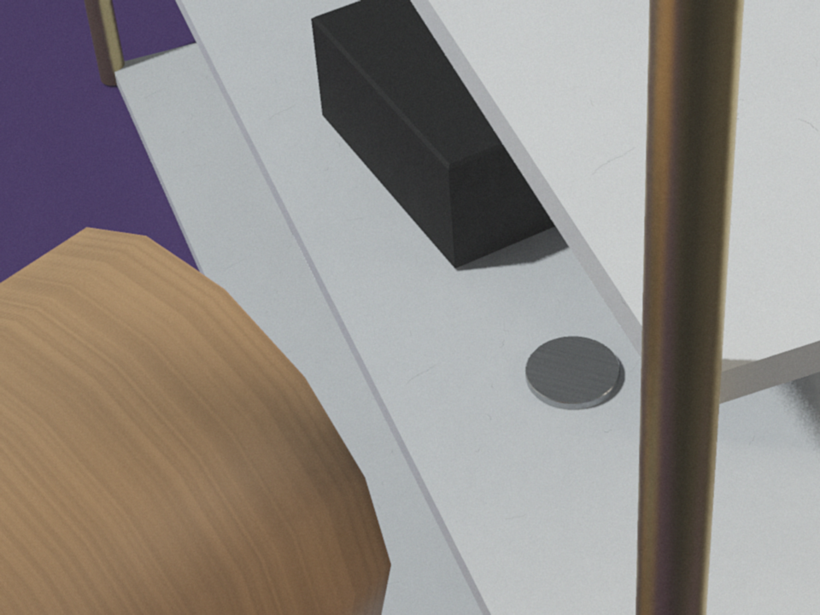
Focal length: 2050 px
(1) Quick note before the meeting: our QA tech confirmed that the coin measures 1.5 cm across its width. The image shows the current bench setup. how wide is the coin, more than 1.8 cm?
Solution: no
